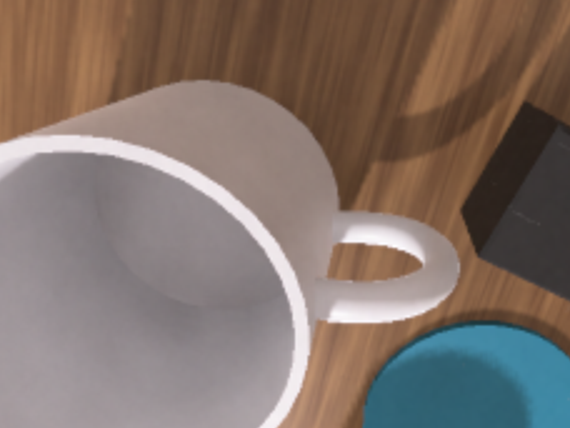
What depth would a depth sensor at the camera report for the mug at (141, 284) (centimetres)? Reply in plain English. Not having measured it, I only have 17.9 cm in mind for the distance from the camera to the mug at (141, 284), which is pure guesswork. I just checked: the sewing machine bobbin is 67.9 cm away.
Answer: 21.4 cm.
